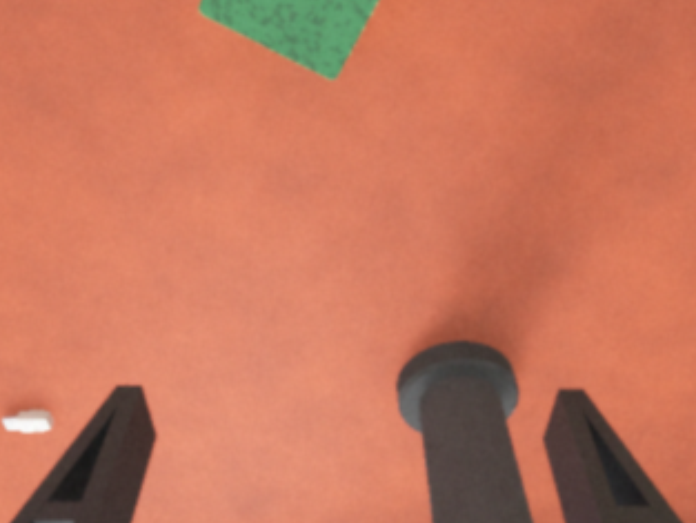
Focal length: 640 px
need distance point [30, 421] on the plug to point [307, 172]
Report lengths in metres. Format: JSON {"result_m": 0.302}
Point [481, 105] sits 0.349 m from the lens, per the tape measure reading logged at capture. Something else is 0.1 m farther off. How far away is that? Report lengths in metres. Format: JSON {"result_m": 0.449}
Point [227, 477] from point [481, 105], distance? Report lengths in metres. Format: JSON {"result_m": 0.382}
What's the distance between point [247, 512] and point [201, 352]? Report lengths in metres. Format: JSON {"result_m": 0.204}
